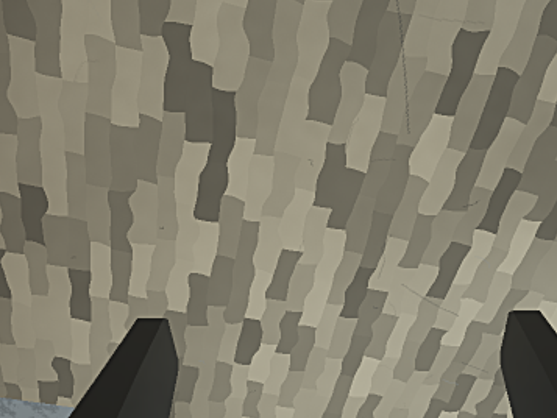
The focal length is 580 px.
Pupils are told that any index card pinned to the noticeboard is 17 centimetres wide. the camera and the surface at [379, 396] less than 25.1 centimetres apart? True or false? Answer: false
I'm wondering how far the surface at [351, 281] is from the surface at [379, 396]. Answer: 10 centimetres
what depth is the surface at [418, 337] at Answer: 33.9 centimetres
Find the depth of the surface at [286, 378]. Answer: 36.5 centimetres
